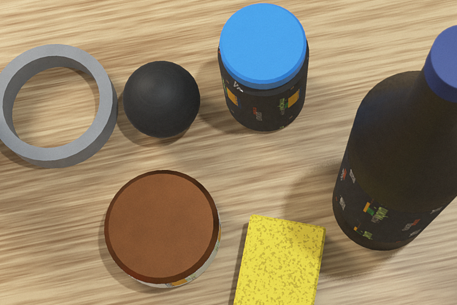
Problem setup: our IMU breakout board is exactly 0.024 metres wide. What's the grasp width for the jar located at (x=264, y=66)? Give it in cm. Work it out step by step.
Depth ≈ 57.0 cm
Edges: (221, 75), (308, 58)
Span in the image = √((308 − 221)² + (75 − 58)²) = 89 px
Focal length ≈ 820 px
Actual span = depth × span in the image ÷ focal length = 57.0 × 89 ÷ 820 = 6.2 cm
